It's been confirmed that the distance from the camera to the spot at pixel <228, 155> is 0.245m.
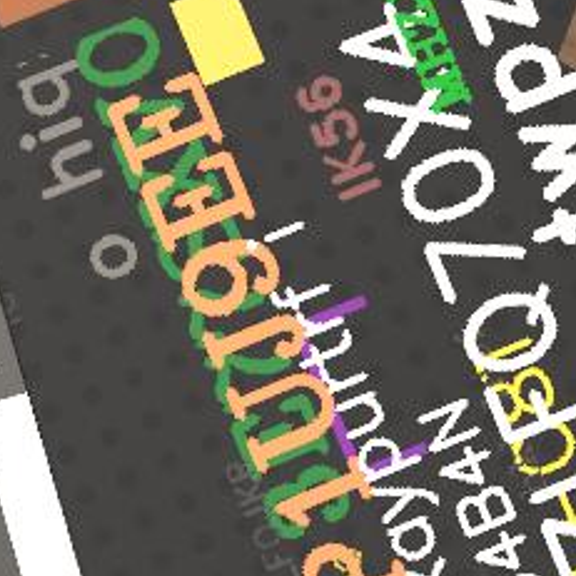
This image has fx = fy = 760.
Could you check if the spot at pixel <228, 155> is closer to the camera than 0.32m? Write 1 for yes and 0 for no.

1

